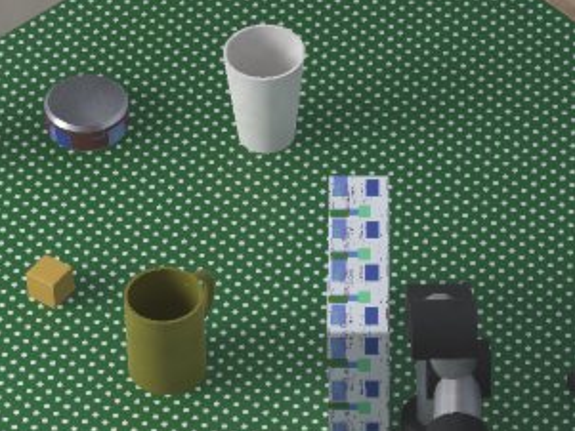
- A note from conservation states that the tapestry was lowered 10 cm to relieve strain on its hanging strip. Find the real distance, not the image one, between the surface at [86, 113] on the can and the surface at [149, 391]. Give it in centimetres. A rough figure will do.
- approximately 36 cm
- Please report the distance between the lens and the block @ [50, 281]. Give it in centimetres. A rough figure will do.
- approximately 470 cm
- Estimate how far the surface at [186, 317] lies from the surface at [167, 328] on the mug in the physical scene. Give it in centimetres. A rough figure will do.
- approximately 2 cm
